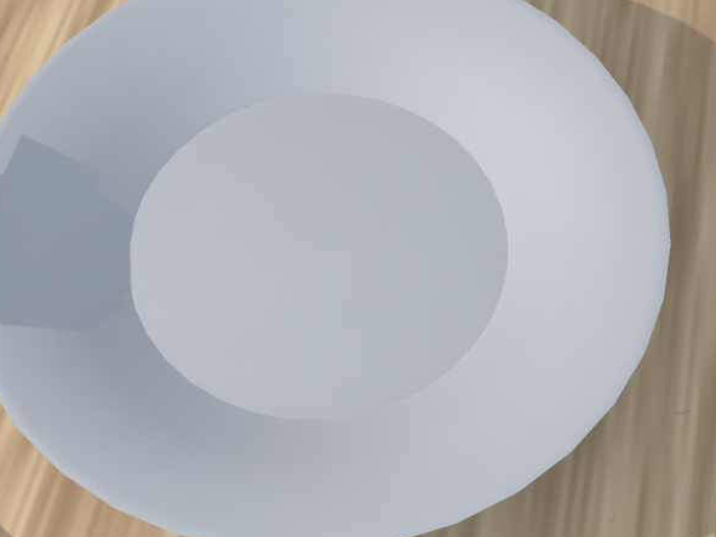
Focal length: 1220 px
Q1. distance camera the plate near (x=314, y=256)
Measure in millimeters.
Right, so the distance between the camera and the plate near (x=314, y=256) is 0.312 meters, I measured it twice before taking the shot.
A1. 312

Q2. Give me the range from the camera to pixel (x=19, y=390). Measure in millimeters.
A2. 278

